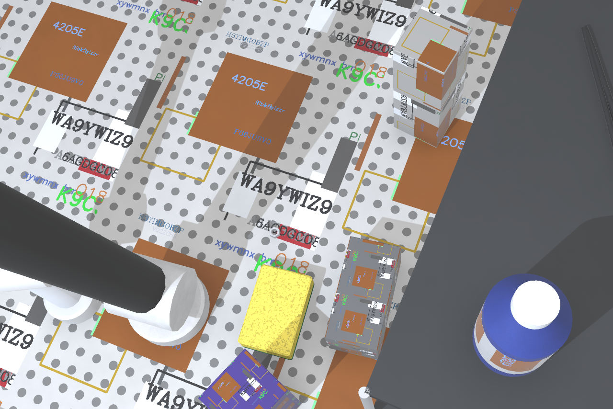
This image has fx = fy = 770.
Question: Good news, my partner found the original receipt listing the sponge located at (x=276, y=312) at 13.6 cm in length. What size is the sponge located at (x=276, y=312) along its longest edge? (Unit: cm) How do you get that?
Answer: Actual size = 13.6 cm (from the question)
There's nothing to calculate: the length is 13.6 cm.
